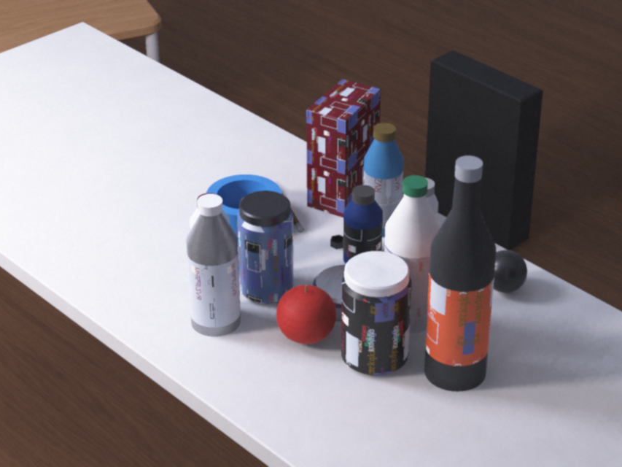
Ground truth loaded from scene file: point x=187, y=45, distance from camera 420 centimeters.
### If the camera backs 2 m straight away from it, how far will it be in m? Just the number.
6.2

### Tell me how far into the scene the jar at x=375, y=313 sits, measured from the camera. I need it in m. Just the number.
1.73

